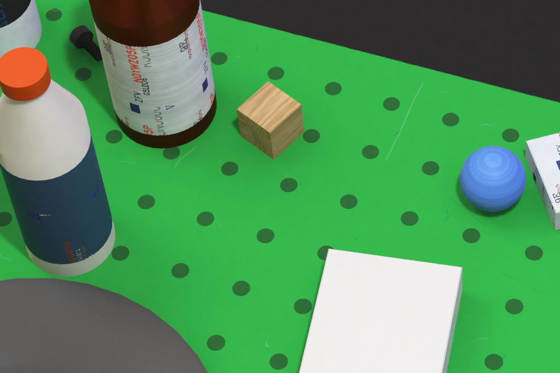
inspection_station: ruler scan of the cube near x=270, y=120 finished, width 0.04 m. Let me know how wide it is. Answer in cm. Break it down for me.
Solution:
True span = 4.0 cm (given)
Answer: 4.0 cm
